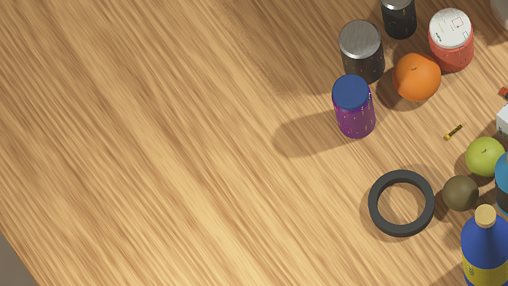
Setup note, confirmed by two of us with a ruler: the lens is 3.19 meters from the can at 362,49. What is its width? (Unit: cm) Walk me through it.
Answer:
Depth = 319.0 cm (your figure)
Endpoints: (341, 55), (382, 47)
Size in the image = sqrt((382 - 341)**2 + (55 - 47)**2) = 42 px
Focal length ~ 2160 px
Real size = depth * size in the image / focal length = 319.0 * 42 / 2160 = 6.2 cm
